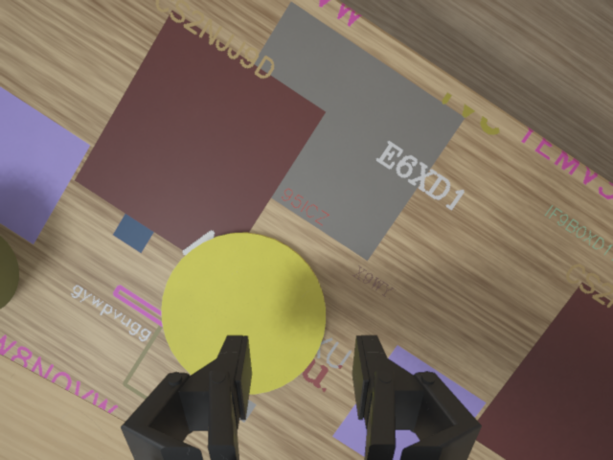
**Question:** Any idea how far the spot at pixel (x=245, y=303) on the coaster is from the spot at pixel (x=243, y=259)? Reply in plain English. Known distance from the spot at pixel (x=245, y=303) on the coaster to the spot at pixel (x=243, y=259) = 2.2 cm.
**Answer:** It's 2.2 cm, as stated.

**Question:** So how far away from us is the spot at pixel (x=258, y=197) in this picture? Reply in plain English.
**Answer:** 17.9 cm.

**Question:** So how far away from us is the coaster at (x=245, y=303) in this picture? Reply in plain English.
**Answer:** The depth is 18.1 cm.

